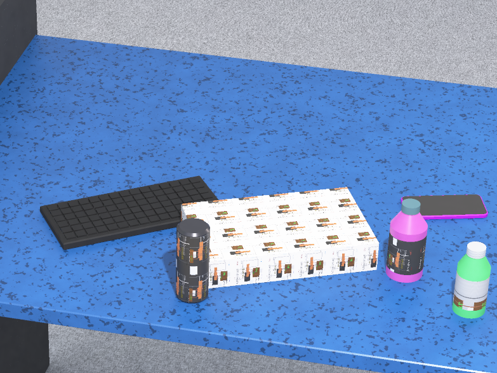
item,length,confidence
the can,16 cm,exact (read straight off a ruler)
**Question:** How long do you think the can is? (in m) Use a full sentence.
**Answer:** The span of the can along its longest direction is 0.16 m.

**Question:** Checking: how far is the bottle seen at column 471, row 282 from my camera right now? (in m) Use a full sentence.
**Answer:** Seen from the camera, the bottle seen at column 471, row 282 lies at a depth of 2.95 m.

